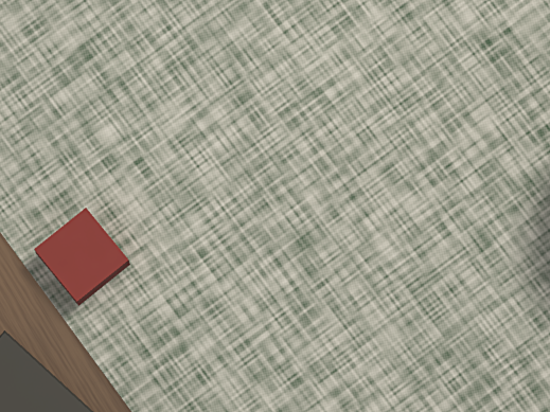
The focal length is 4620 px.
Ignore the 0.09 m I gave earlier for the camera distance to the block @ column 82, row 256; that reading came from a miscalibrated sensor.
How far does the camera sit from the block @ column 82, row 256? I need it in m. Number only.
1.85
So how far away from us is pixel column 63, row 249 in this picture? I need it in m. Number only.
1.85
